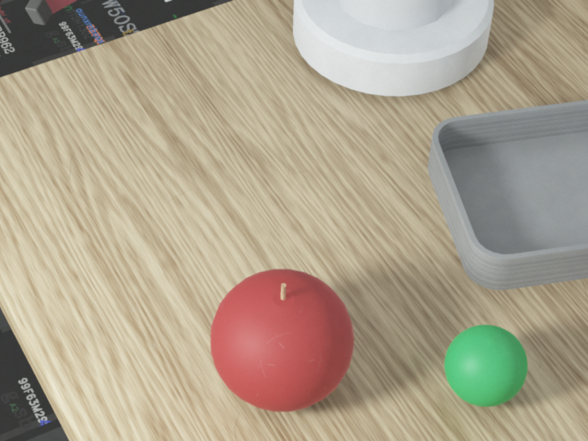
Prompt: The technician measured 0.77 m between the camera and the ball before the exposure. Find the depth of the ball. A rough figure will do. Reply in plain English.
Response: The stated value is 0.77 m.

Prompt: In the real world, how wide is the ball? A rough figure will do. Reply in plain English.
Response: 0.05 m

